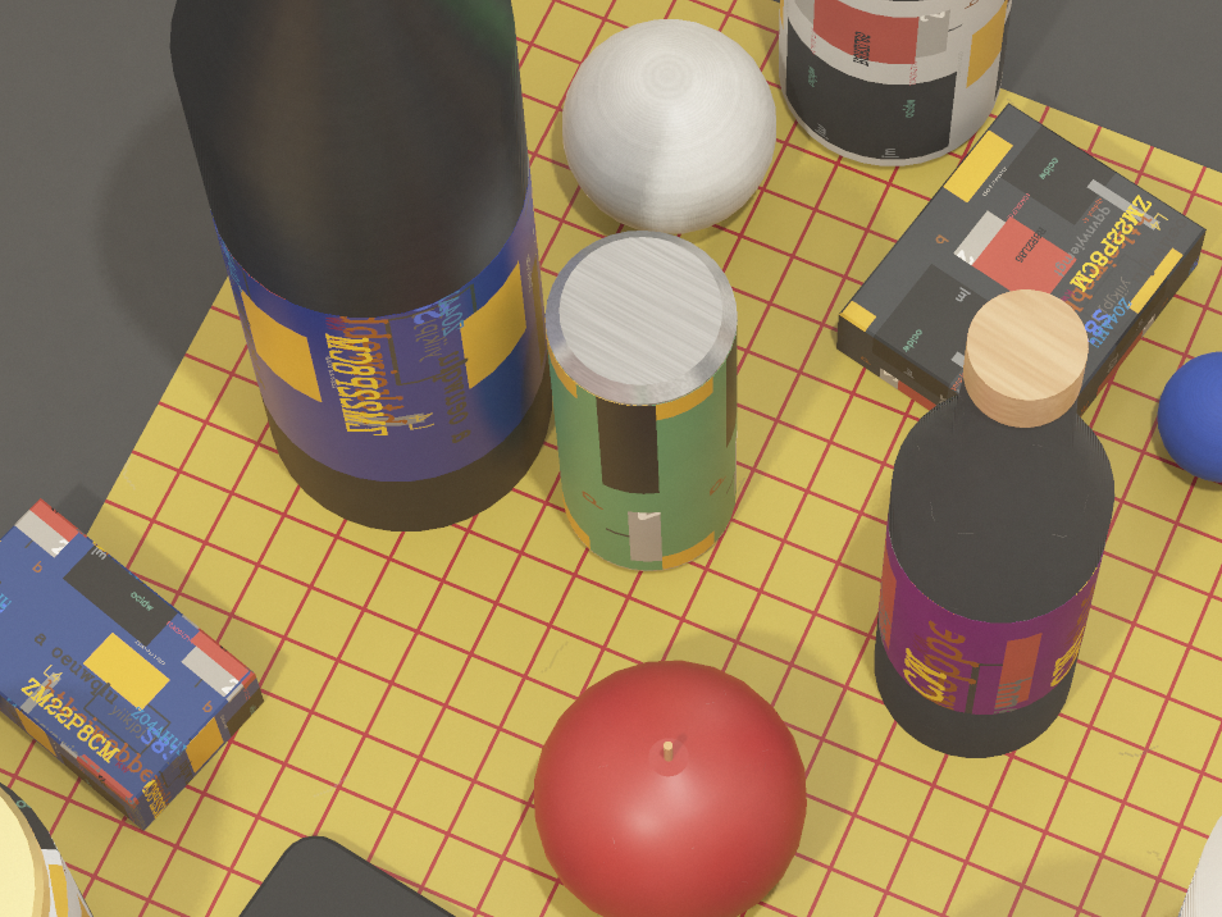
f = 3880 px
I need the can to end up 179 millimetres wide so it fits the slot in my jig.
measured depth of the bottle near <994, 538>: 1015 millimetres
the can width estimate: 51 millimetres
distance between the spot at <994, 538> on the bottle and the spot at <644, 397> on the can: 109 millimetres
